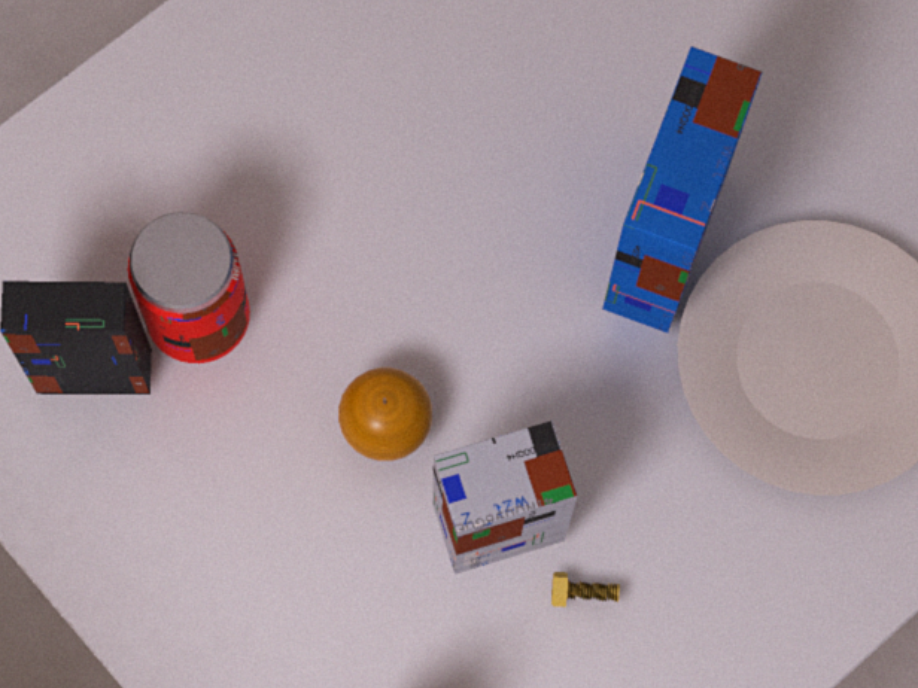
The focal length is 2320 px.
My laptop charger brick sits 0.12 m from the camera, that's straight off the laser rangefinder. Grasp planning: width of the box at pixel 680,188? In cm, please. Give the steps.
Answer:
Depth ~ 175.7 cm
Edges: (642, 175), (716, 203)
Span in the image = sqrt((716 - 642)**2 + (203 - 175)**2) = 79 px
Actual span = depth * span in the image / focal length = 175.7 * 79 / 2320 = 6.0 cm
